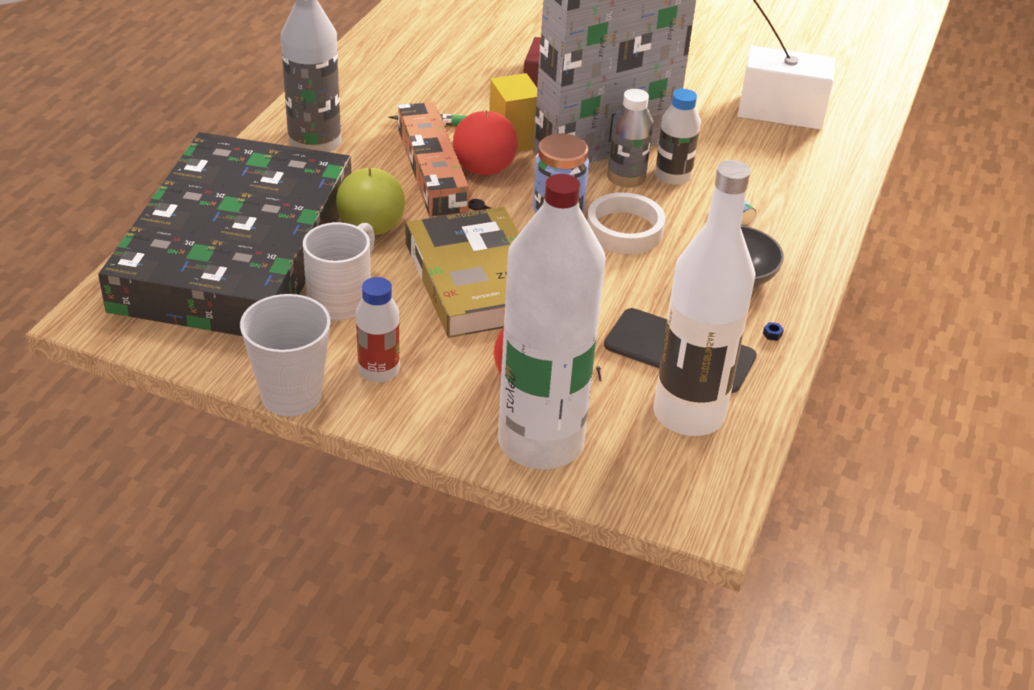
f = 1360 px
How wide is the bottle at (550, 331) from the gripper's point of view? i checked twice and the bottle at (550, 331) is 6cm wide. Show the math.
Actual span = 6.0 cm (from the question)
There's nothing to calculate: the width is 6.0 cm.
